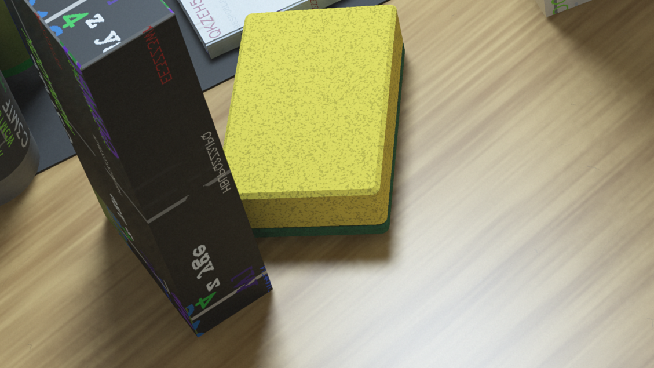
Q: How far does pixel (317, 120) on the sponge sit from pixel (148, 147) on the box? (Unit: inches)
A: 5
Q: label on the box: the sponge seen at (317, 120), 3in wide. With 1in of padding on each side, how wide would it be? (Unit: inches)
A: 5
